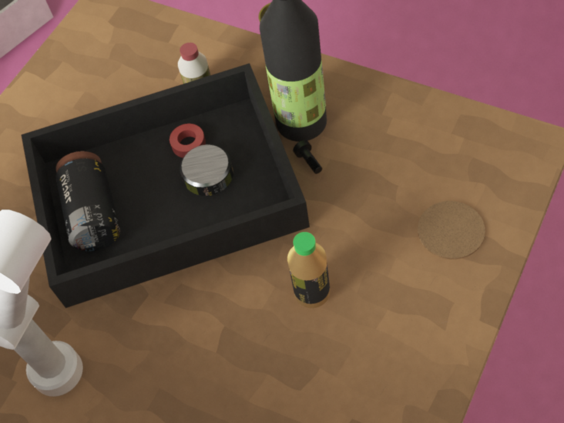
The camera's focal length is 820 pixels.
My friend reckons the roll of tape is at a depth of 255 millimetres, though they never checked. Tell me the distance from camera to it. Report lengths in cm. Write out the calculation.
Physical size: about 5.8 cm
Opposite edges: (171, 147), (201, 130)
Apparent size = sqrt((201 - 171)^2 + (147 - 130)^2) = 34 px
Depth = focal length * physical size / apparent size = 820 * 5.8 / 34 = 139.9 cm
